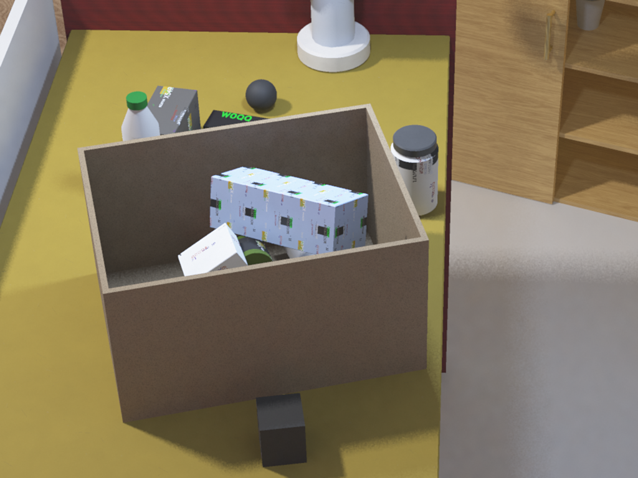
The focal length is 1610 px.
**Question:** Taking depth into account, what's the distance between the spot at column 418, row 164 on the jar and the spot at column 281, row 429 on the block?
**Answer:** 0.51 m

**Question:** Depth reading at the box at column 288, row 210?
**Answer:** 2.02 m

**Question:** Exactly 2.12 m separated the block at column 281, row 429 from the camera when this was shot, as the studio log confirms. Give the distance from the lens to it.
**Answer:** 2.12 m

